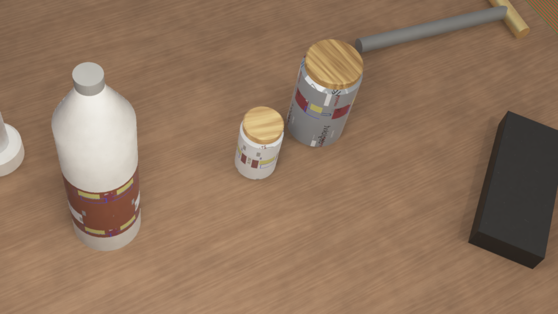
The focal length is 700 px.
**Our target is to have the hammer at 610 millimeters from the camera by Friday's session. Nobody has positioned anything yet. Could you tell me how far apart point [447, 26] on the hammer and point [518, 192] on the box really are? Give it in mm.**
~340 millimeters

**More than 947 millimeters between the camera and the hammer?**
yes

